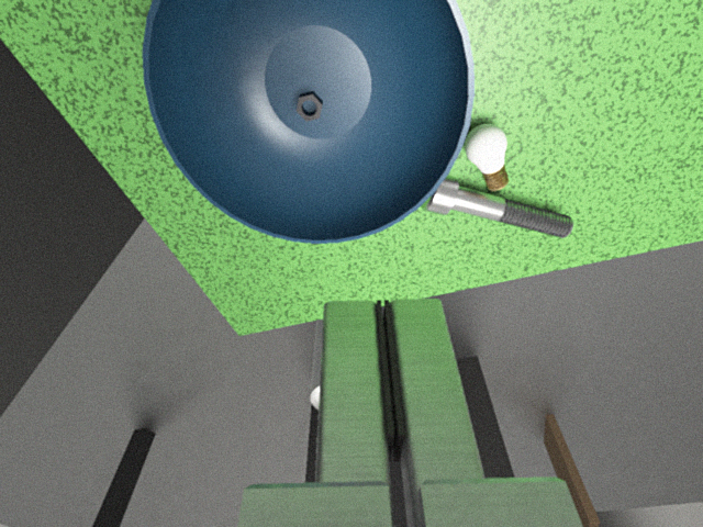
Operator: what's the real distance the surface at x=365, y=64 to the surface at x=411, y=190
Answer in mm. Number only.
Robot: 86
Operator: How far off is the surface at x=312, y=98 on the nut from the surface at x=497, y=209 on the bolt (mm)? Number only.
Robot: 161
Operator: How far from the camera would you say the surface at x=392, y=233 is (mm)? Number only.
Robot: 337
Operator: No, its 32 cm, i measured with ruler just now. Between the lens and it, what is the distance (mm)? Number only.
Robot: 320
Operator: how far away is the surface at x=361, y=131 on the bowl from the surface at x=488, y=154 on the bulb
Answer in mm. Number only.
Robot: 85
